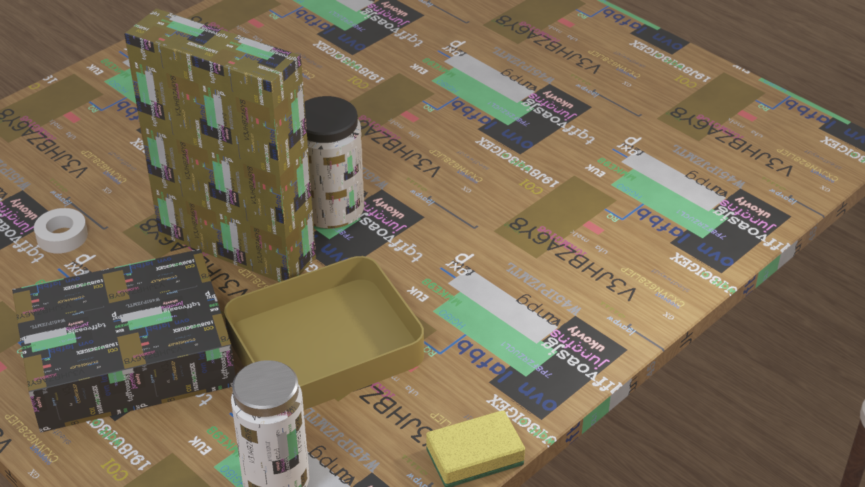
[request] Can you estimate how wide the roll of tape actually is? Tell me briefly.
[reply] roughly 6 centimeters
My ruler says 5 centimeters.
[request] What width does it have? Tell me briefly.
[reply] Based on your figure, 5 centimeters.
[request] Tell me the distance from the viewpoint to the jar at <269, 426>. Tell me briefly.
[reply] 112 centimeters from the camera.
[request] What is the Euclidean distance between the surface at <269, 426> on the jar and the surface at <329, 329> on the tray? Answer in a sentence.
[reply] I get 23 centimeters.
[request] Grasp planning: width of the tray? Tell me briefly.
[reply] 16 centimeters
